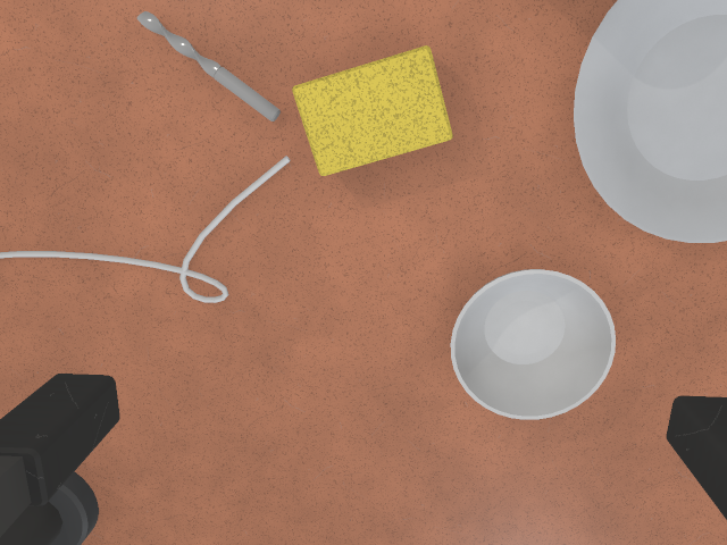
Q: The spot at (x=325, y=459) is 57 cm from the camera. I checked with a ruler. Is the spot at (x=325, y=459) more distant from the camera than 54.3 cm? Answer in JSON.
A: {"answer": true}
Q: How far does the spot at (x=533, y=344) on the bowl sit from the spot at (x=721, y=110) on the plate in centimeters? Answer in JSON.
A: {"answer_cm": 24.5}
